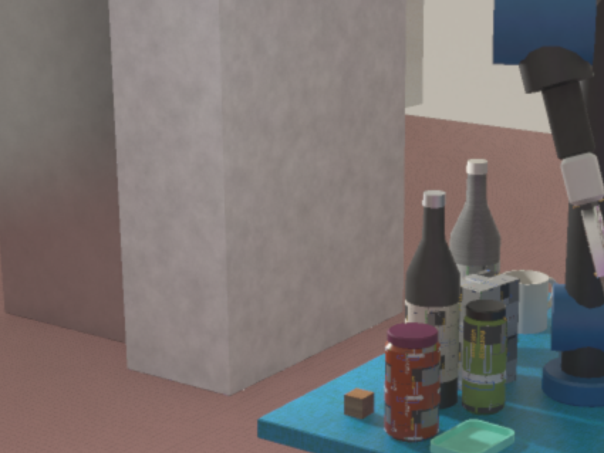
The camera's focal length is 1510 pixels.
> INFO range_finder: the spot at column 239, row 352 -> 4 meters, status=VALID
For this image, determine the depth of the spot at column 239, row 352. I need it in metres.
It's 4 meters away.
